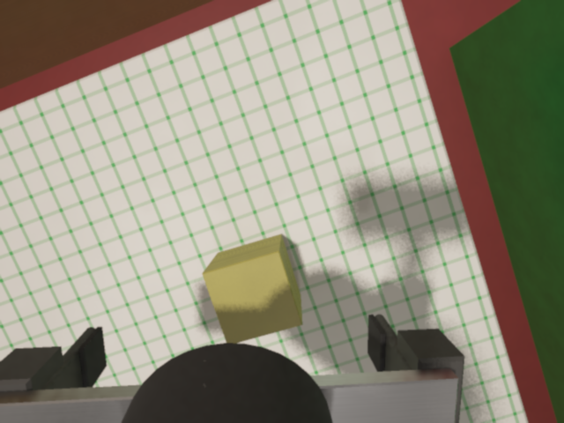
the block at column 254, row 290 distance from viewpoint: 0.208 m
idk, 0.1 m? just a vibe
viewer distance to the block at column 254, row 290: 0.208 m
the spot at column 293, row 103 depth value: 0.235 m
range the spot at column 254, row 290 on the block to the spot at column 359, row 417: 0.108 m
